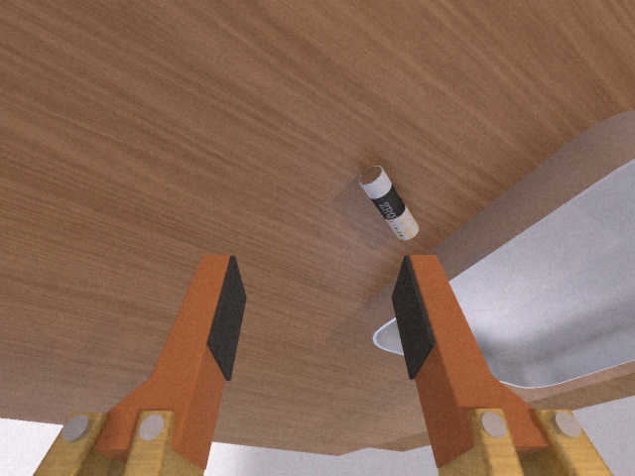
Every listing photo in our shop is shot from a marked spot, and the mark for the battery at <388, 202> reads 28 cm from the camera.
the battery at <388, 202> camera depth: 28 cm.
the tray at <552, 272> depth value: 38.9 cm.
